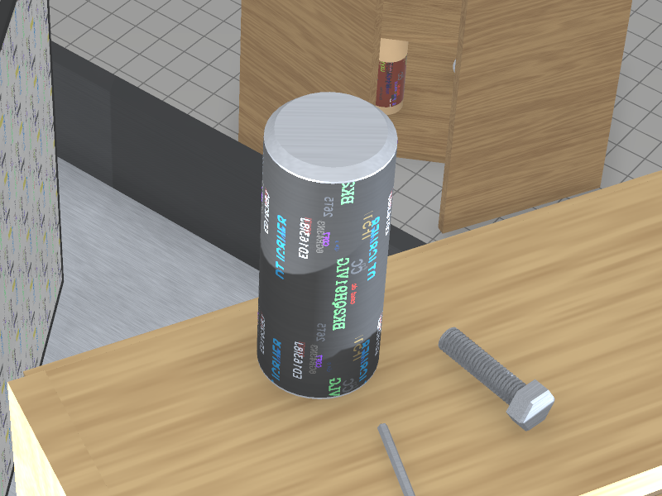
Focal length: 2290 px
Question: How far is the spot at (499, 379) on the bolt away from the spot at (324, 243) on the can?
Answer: 4.5 inches

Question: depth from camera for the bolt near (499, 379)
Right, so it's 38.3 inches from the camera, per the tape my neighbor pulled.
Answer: 38.3 inches

